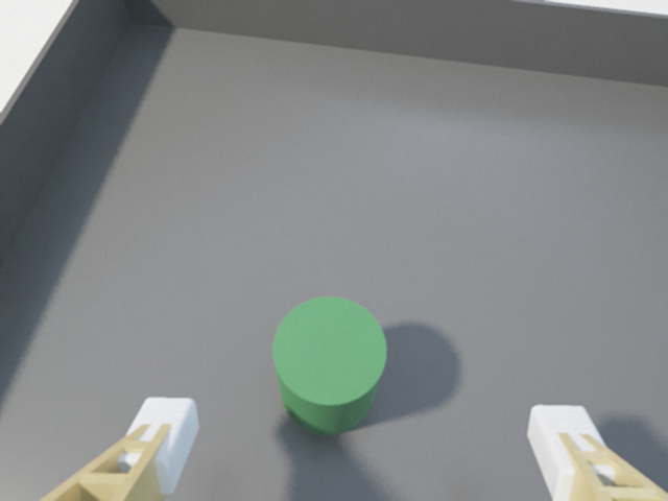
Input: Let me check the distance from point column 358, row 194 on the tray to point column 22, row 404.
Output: 12.6 cm
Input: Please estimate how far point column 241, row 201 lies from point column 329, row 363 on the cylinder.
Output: 8.5 cm
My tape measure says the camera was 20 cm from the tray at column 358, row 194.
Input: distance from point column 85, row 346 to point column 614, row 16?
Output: 22.7 cm
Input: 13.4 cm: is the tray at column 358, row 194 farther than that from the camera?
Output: yep
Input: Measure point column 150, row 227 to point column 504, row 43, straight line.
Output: 16.3 cm
